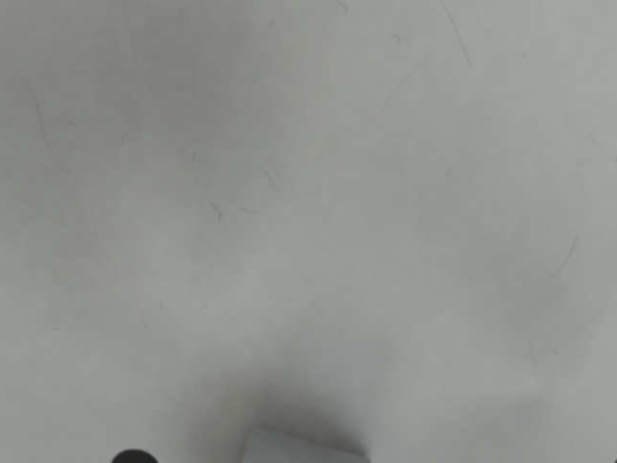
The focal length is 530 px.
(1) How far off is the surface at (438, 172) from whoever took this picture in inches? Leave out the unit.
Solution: 4.9
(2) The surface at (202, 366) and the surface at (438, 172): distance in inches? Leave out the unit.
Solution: 3.1
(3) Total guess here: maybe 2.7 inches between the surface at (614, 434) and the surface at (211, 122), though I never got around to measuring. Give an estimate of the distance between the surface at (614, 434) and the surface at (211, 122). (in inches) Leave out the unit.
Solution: 5.2
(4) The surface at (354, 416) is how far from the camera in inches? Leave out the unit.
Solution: 5.6
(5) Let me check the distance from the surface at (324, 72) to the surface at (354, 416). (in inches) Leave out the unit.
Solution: 3.5
